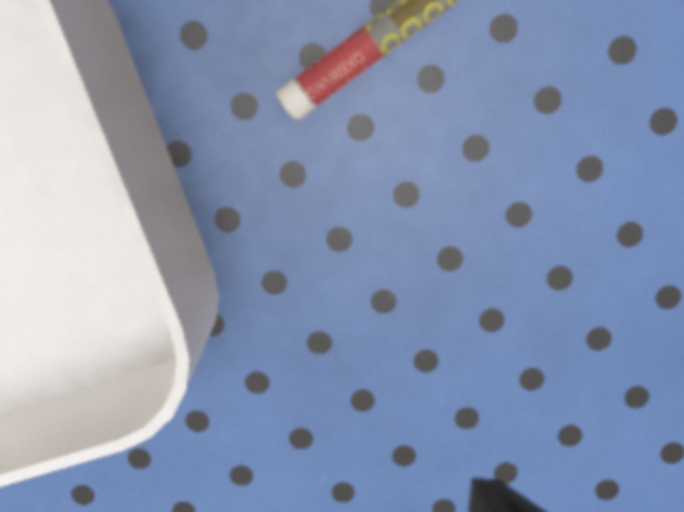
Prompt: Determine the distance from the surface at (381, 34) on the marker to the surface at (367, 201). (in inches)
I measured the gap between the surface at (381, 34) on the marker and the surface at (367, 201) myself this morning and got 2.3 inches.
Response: 2.3

